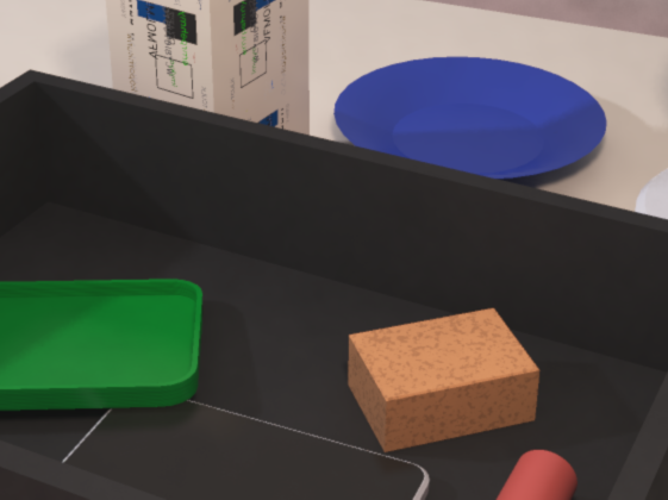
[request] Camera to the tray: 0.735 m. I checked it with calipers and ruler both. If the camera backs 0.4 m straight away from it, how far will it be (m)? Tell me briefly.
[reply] Going by the figure you gave, it's 1.135 m.
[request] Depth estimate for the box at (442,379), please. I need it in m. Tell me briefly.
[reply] It's 0.677 m away.
